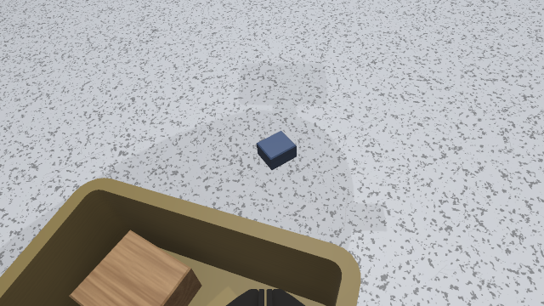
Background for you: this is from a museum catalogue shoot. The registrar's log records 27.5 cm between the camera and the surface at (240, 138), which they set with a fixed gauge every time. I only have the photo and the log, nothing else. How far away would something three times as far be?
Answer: That comes to 82.5 cm.
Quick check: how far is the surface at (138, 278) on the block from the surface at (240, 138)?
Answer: It comes to 13.4 cm.
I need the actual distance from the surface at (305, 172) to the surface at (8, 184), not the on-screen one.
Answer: It comes to 22.8 cm.
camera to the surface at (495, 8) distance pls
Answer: 38.5 cm.
